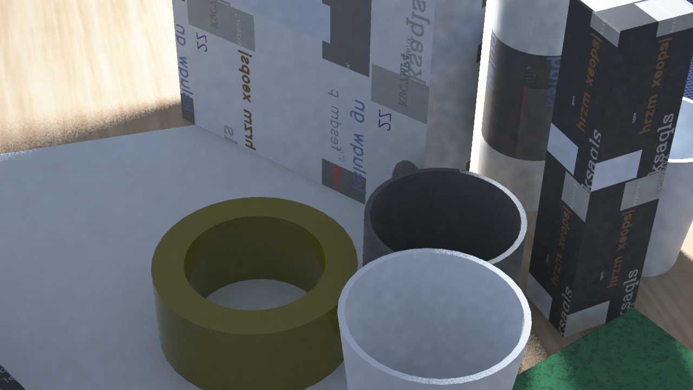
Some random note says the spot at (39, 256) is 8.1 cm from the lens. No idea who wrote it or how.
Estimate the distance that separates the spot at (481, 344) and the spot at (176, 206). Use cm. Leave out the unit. 26.3
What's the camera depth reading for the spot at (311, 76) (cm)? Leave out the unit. 70.4
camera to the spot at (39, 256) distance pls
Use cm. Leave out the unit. 69.1
